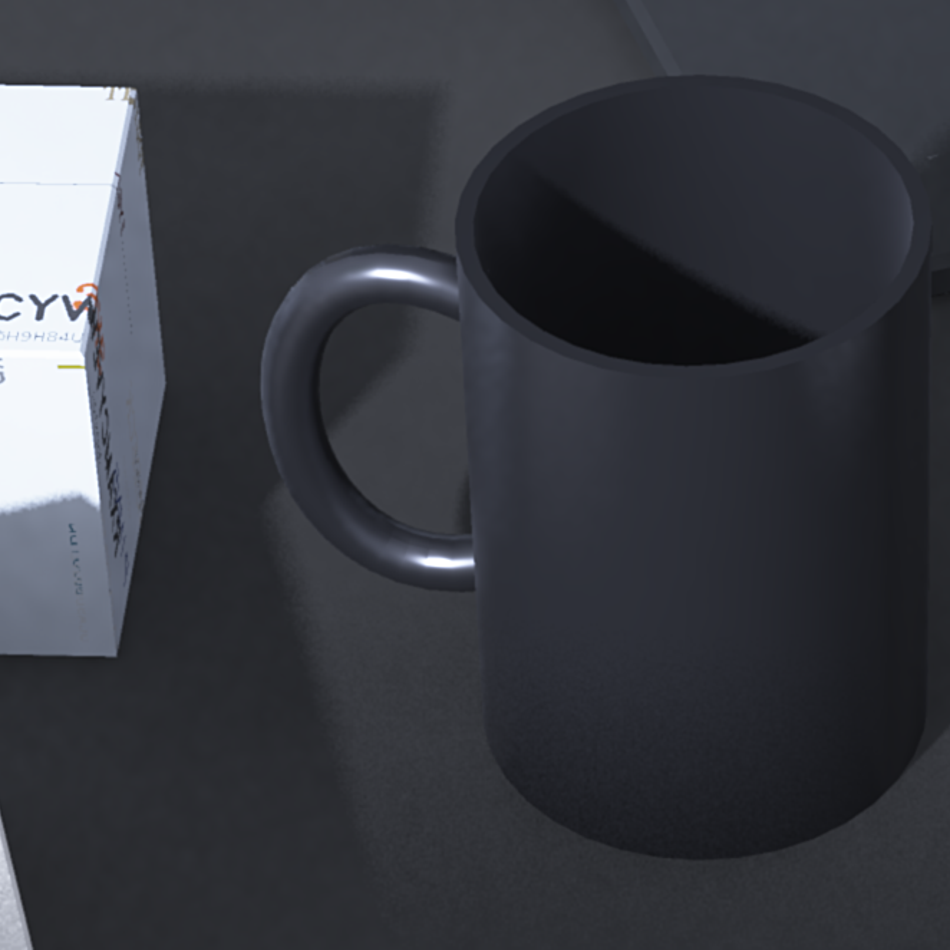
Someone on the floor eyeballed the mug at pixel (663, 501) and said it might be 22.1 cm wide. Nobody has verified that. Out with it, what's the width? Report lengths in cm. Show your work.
Depth: about 103.0 cm
Edge pixels: (277, 467), (929, 467)
Size in the image = 929 - 277 = 652 px
Focal length: about 6160 px
Actual size = depth * size in the image / focal length = 103.0 * 652 / 6160 = 10.9 cm
